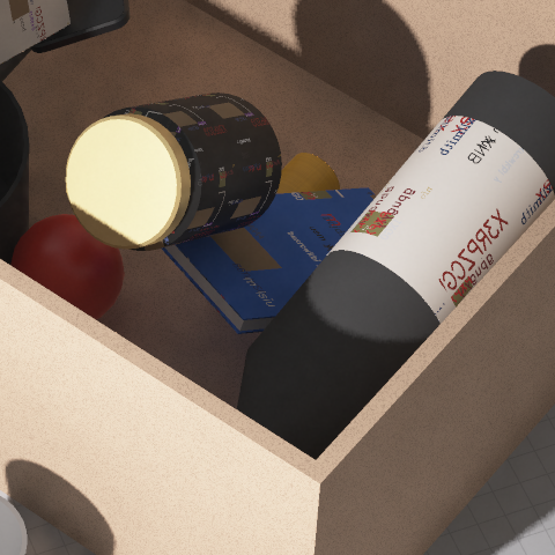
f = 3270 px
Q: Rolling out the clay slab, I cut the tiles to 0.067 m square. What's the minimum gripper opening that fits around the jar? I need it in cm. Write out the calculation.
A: Depth ≈ 191.7 cm
Opposite edges: (156, 103), (190, 240)
Size in pixels = sqrt((190 - 156)^2 + (240 - 103)^2) = 141 px
Physical size = depth * size in pixels / focal length = 191.7 * 141 / 3270 = 8.3 cm
